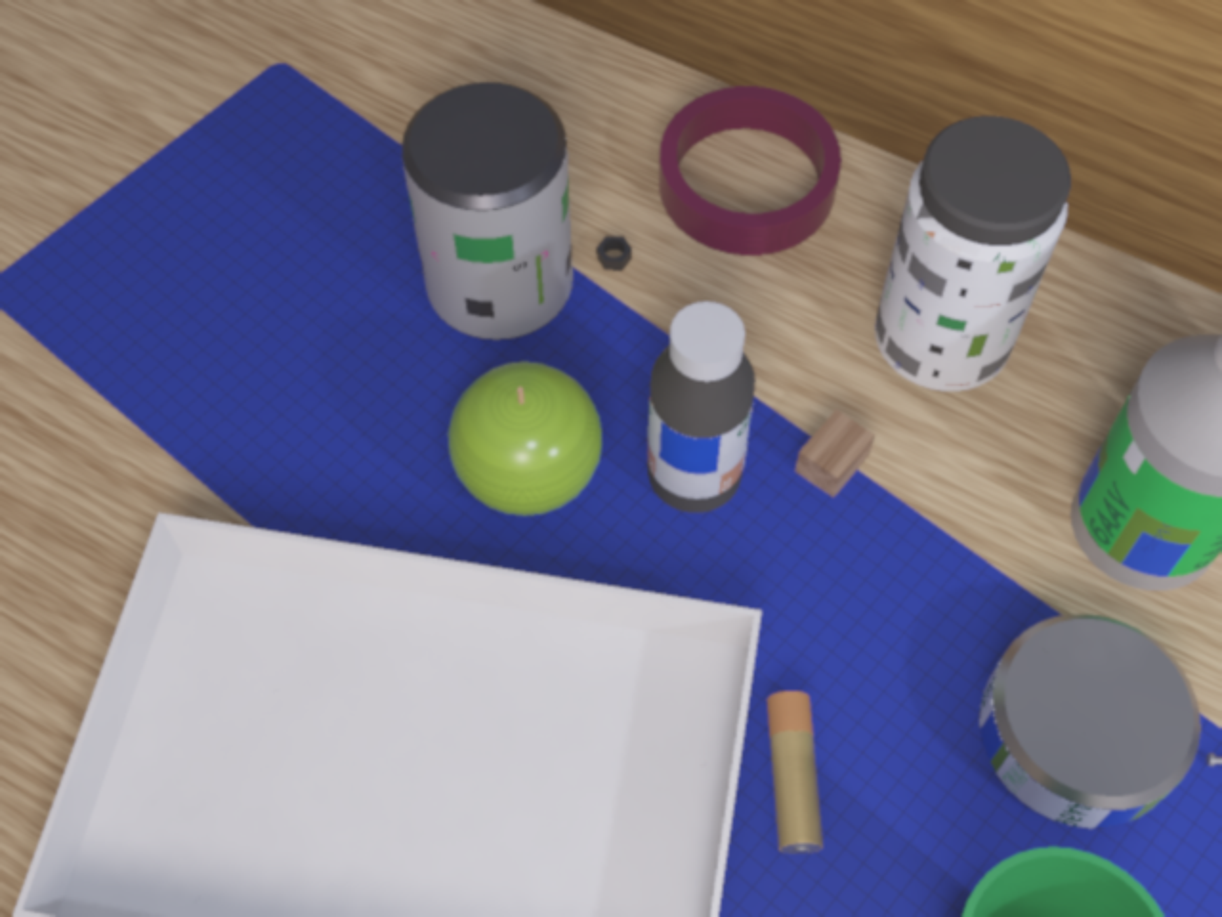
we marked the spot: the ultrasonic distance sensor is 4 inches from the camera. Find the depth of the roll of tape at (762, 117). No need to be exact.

about 32 inches

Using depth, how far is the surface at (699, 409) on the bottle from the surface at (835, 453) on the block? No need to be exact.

about 4 inches

